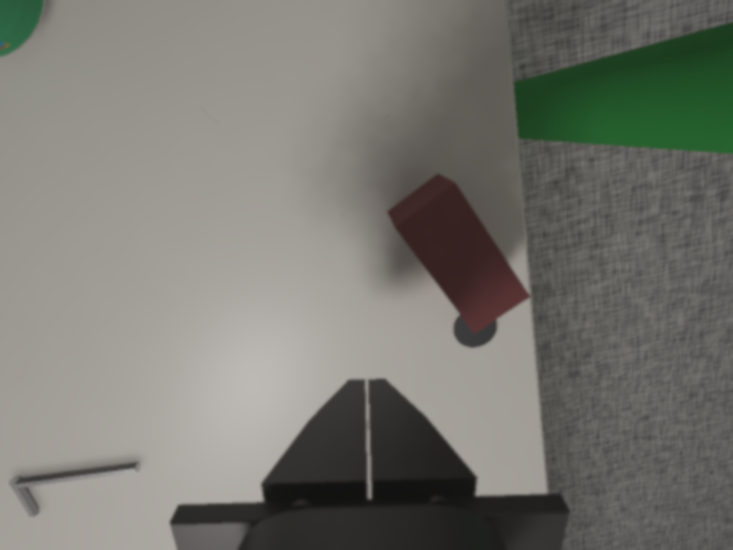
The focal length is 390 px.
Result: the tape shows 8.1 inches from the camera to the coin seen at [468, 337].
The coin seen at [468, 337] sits 8.1 inches from the camera.
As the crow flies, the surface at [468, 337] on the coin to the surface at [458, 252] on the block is 2.6 inches.
